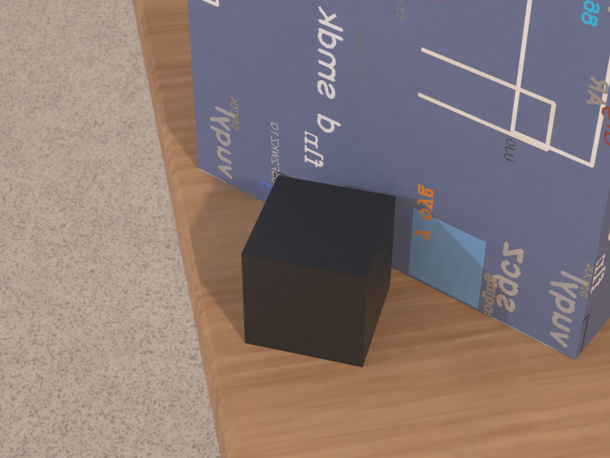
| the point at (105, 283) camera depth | 68.3 in |
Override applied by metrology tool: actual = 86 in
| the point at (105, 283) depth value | 86 in |
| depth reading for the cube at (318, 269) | 19.3 in |
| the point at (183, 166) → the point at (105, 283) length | 62.9 in |
